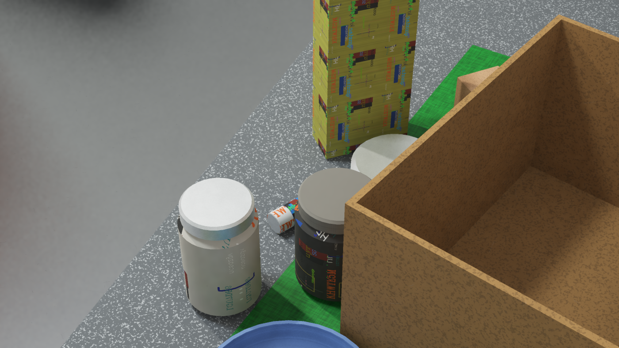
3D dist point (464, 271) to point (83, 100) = 60.6 in
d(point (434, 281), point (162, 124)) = 54.9 in
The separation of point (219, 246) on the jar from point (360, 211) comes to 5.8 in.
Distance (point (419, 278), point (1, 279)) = 49.2 in
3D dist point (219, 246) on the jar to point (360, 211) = 5.8 in
